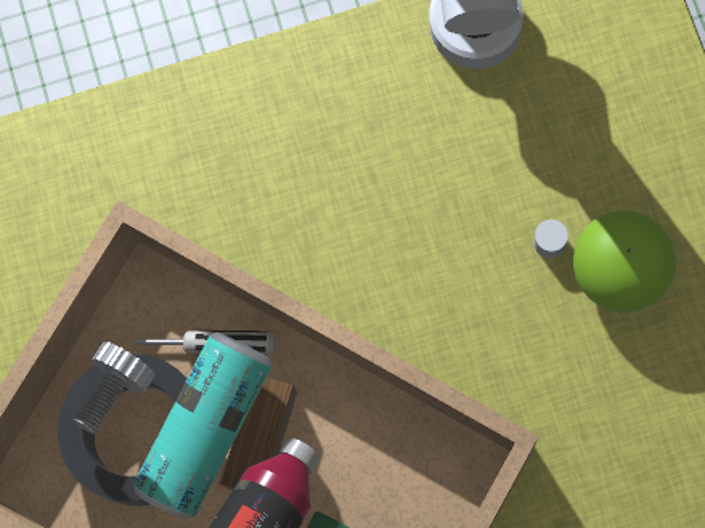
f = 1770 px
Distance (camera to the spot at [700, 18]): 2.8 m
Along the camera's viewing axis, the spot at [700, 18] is 2.8 m out.
